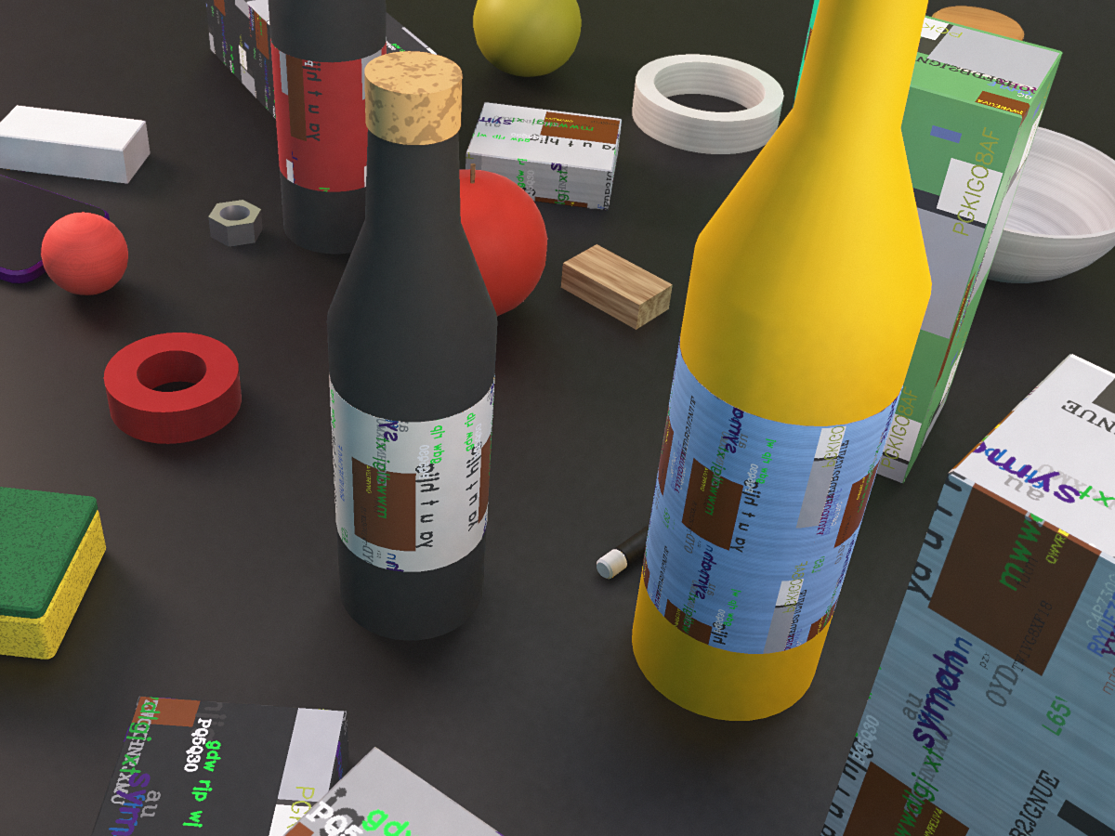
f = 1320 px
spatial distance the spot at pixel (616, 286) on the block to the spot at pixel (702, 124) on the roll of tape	0.198 meters
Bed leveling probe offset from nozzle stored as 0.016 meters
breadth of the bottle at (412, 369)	0.058 meters
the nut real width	0.029 meters
